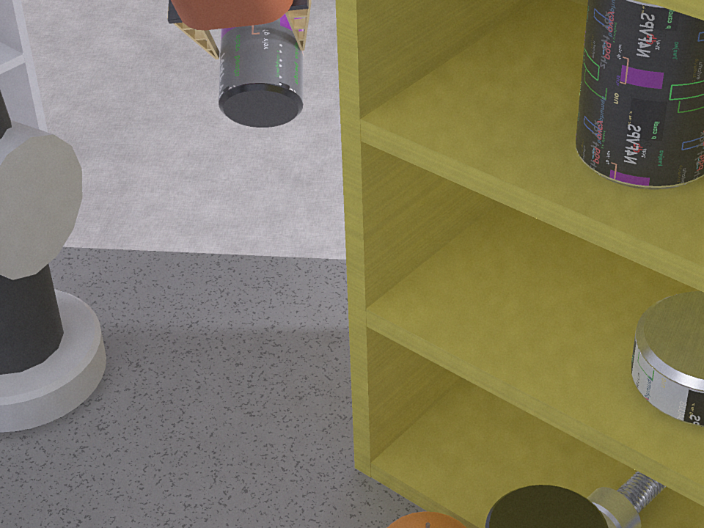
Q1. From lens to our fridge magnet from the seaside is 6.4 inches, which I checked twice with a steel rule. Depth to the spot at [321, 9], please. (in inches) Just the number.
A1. 109

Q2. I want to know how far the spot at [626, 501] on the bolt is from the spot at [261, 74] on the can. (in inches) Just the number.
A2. 19.7

